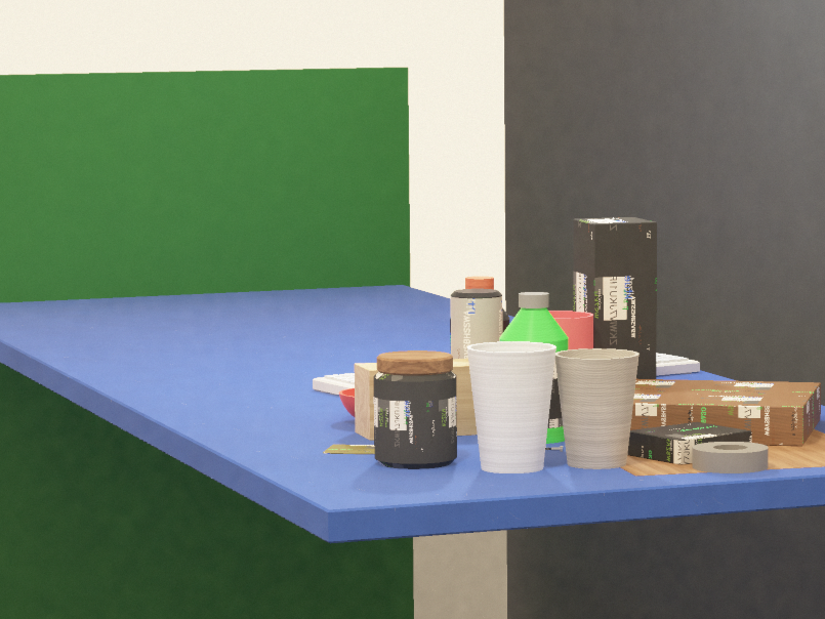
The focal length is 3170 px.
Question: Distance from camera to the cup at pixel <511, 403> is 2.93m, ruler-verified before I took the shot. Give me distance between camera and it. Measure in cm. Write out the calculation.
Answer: Depth = 293.0 cm (as stated)
Answer: 293.0 cm
